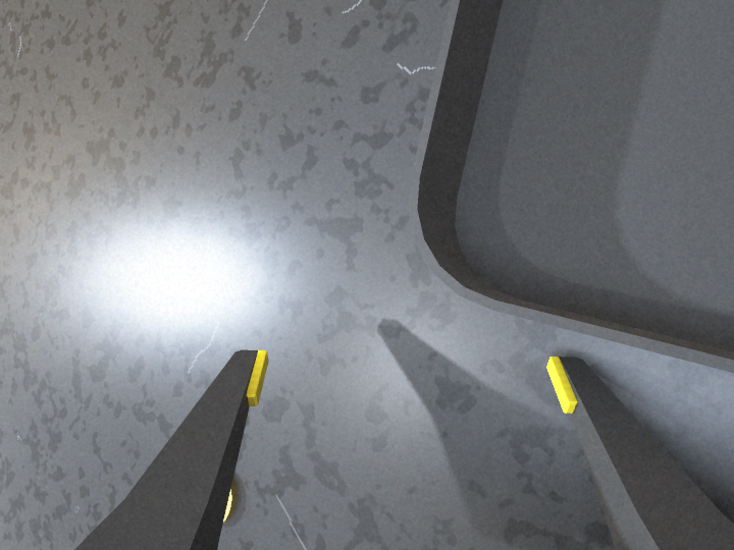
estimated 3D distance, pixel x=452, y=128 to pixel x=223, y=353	11.9 centimetres
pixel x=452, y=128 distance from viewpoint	12.9 centimetres
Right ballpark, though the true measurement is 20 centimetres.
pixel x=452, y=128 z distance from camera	20 centimetres
